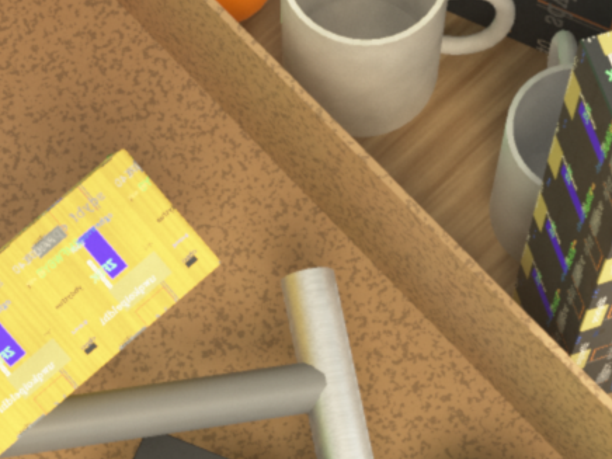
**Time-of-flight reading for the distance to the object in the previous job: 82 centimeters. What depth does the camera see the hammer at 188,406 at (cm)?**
101.5 centimeters

